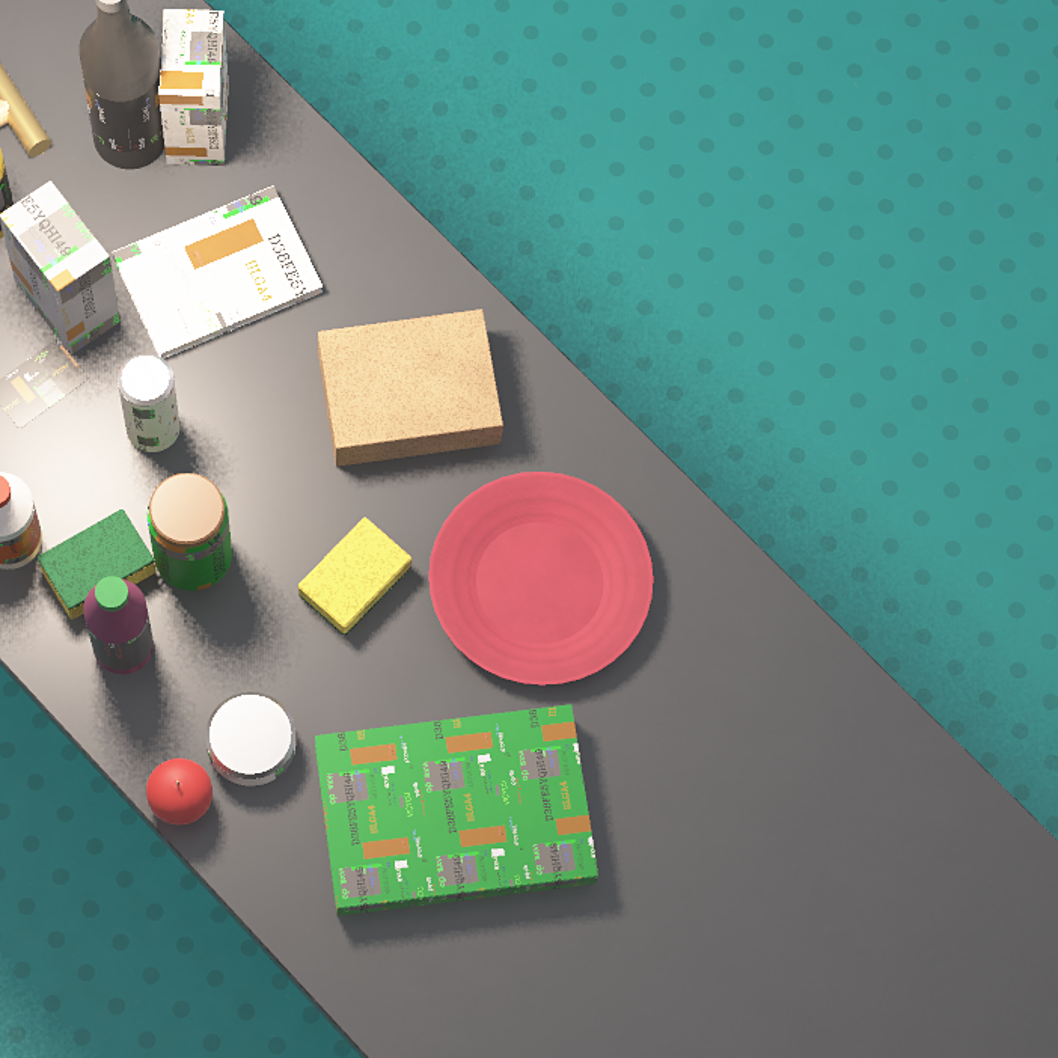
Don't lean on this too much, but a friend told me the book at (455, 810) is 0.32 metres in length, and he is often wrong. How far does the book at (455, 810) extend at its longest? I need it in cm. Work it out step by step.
Depth ≈ 285.5 cm
Endpoints: (326, 825), (583, 793)
Size in pixels = √((583 - 326)² + (825 - 793)²) = 259 px
Focal length ≈ 3060 px
Physical size = depth · size in pixels / focal length = 285.5 · 259 / 3060 = 24.2 cm
